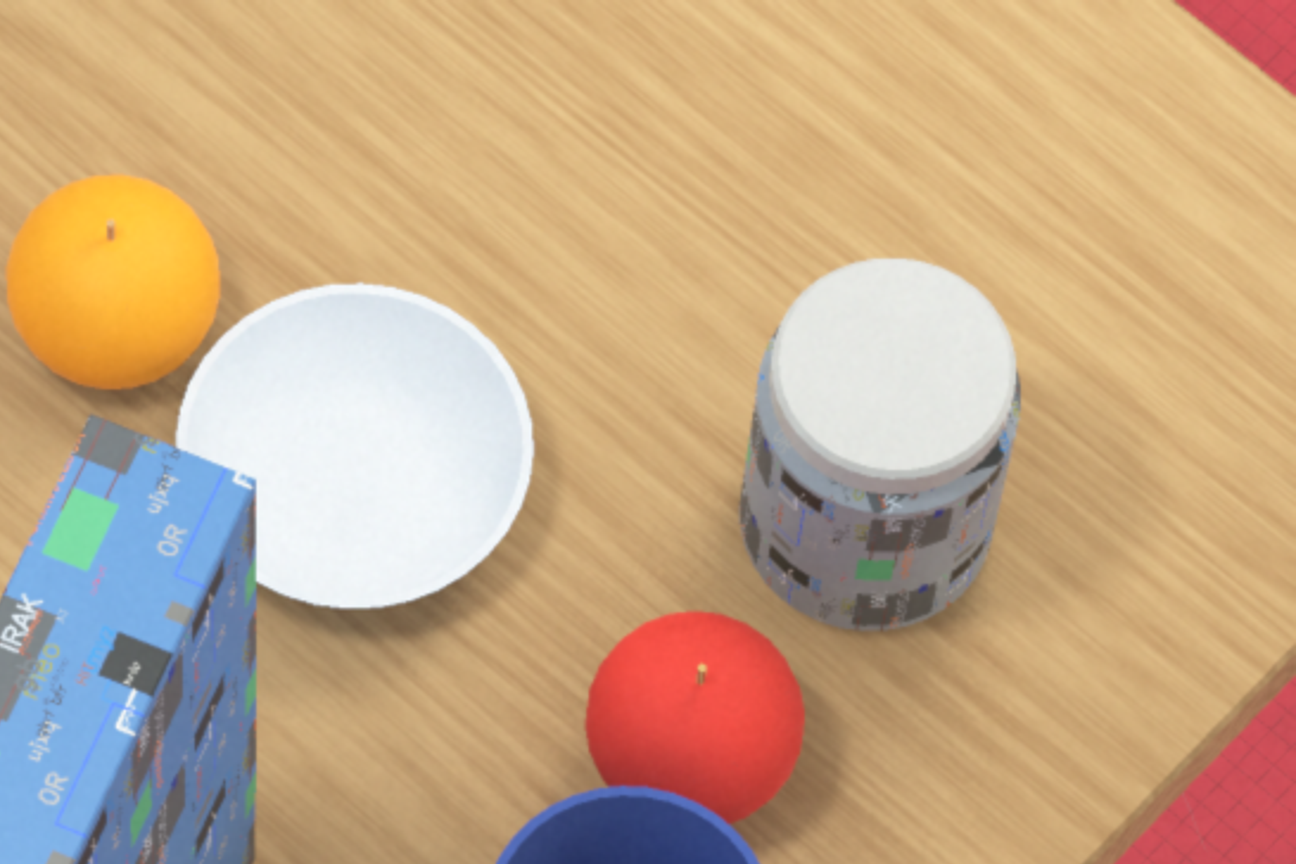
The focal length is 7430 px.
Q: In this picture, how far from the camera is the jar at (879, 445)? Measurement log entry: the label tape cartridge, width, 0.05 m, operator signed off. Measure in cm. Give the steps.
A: Actual size ≈ 7.7 cm
Edges: (753, 423), (1008, 465)
Size in pixels = √((1008 - 753)² + (465 - 423)²) = 258 px
Distance from the camera = focal length × actual size / size in pixels = 7430 × 7.7 / 258 = 221.7 cm
